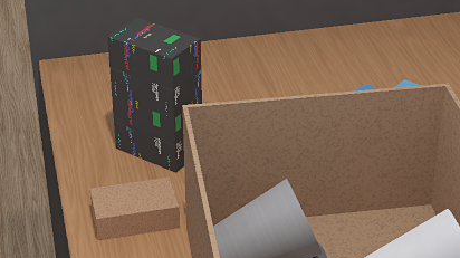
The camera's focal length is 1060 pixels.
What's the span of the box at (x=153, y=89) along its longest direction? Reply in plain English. The overall length of the box at (x=153, y=89) works out to 178 mm.
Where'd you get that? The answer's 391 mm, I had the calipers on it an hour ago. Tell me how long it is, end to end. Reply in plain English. Along its longest axis, the box at (x=153, y=89) measures 391 mm.
